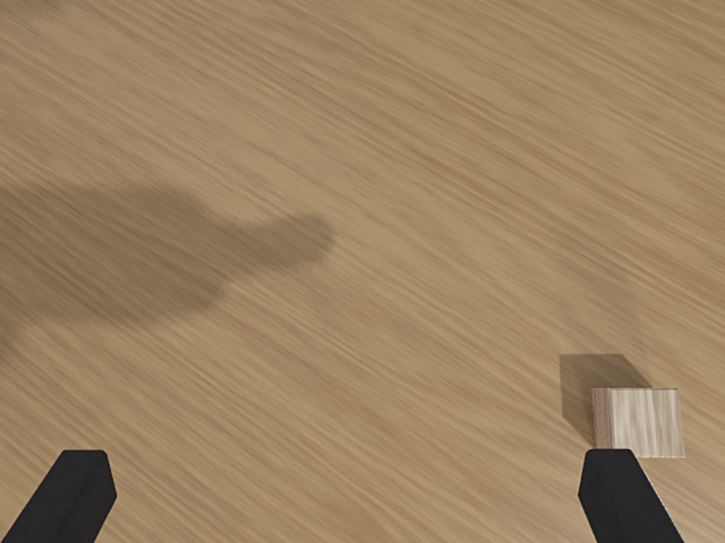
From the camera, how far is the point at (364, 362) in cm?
Approx. 30 cm.
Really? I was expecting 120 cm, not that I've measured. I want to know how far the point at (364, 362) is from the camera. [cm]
Approx. 30 cm.
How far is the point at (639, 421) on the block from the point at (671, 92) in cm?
Approx. 17 cm.
